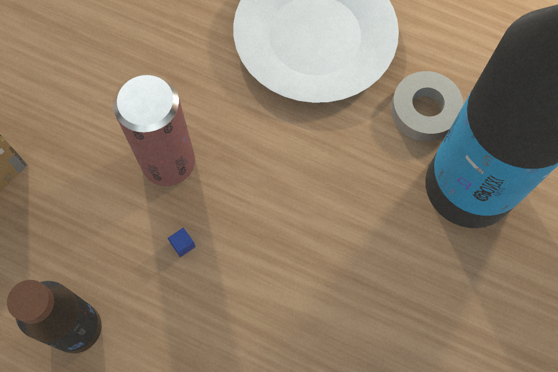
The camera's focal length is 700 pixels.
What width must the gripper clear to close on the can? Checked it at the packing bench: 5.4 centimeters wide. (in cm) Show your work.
Real span = 5.4 cm (as stated)
There's nothing to calculate: the width is 5.4 cm.
